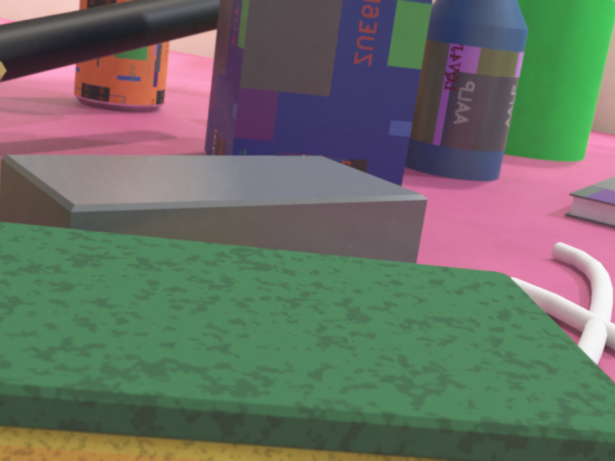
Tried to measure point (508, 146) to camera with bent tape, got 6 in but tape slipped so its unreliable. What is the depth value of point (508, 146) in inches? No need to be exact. 21 in
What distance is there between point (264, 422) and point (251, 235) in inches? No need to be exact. 4 in
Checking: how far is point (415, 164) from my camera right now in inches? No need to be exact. 17 in
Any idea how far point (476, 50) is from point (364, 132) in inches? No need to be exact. 4 in
